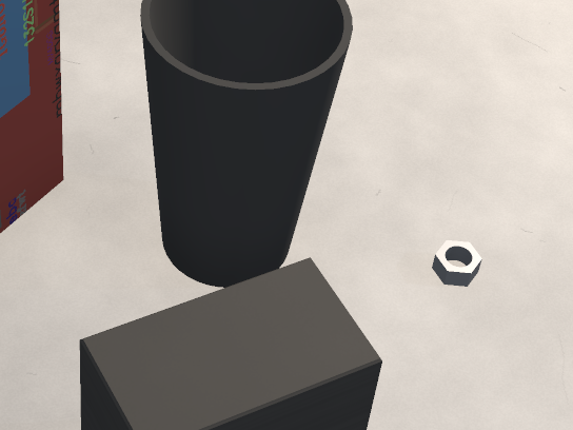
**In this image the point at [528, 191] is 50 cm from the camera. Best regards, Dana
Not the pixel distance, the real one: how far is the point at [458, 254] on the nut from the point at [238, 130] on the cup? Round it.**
Going straight from the point at [458, 254] on the nut to the point at [238, 130] on the cup covers 10 cm.

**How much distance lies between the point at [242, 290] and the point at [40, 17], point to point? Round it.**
Going straight from the point at [242, 290] to the point at [40, 17] covers 11 cm.

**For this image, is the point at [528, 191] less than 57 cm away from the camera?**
yep

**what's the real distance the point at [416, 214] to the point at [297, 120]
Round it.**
Measured in 3D, the distance from the point at [416, 214] to the point at [297, 120] is 10 cm.

